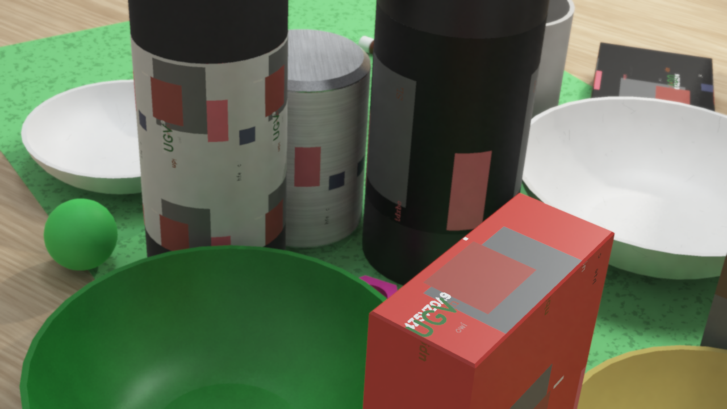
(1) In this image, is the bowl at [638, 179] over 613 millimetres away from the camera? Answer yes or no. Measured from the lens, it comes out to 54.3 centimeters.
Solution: No
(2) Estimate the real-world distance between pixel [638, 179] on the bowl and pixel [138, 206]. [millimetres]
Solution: 246 millimetres
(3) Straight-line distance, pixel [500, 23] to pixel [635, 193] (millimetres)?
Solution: 172 millimetres
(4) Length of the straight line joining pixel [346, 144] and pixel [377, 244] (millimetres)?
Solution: 46 millimetres
